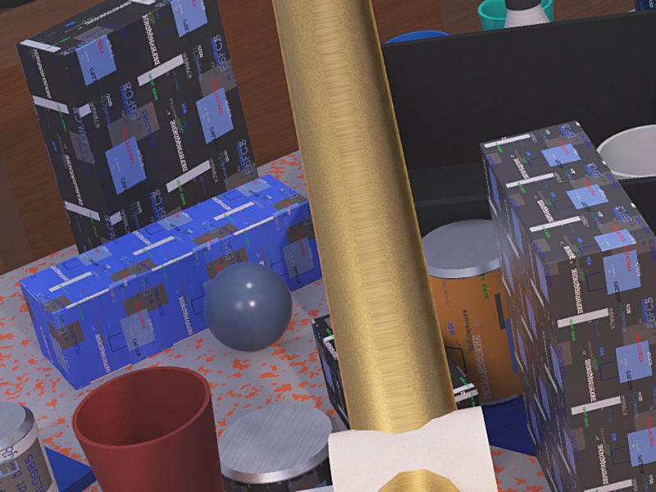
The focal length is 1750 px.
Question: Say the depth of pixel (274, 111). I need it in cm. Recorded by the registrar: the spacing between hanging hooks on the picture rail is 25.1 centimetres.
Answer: ~275.3 centimetres

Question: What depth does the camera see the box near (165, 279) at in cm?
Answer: ~131.5 centimetres

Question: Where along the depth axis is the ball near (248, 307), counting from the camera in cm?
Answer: ~126.8 centimetres

